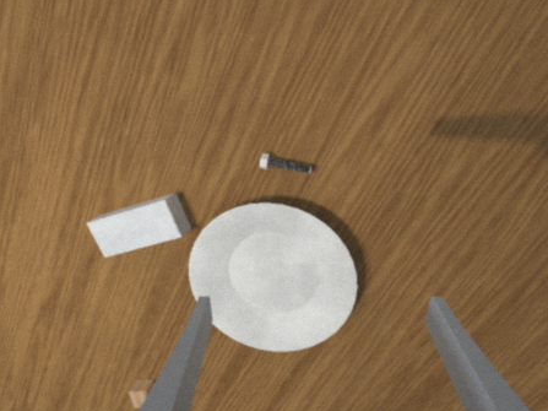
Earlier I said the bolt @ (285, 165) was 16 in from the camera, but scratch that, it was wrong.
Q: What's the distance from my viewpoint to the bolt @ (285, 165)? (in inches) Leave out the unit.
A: 11.6
